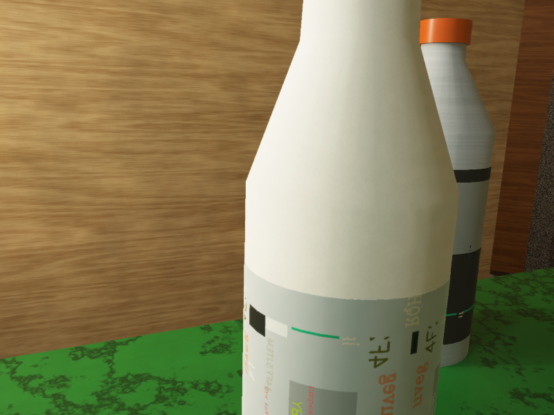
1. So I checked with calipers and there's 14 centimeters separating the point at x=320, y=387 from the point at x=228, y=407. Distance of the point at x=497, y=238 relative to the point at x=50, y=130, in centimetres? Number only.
208.5
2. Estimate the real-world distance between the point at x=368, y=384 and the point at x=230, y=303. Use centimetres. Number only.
54.7
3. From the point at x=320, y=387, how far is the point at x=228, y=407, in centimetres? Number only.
14
